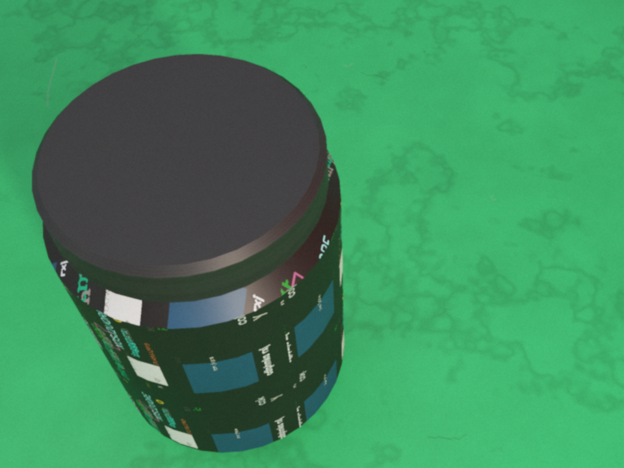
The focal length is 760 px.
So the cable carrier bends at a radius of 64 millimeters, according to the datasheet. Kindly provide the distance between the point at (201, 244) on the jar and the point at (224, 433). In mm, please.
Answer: 91 millimeters
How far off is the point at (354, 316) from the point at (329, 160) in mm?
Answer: 95 millimeters
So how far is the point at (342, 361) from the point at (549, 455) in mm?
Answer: 79 millimeters
